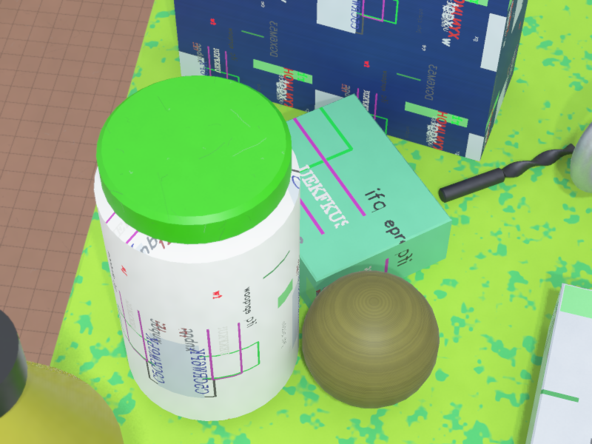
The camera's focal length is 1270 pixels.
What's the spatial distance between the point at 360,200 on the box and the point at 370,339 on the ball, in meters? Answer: 0.088
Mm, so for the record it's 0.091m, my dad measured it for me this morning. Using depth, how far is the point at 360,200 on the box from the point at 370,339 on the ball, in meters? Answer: 0.091
